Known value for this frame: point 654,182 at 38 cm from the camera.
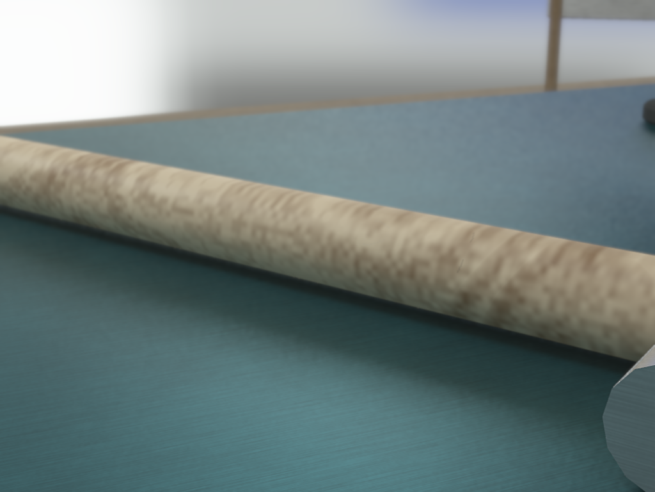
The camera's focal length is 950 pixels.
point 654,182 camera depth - 38 cm.
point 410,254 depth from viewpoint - 23.8 cm.
